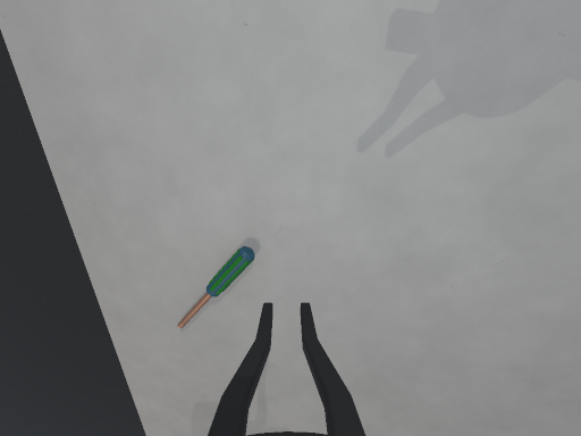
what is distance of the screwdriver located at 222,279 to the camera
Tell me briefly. Close to 272 millimeters.
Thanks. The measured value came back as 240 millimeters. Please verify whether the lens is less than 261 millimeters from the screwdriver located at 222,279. yes
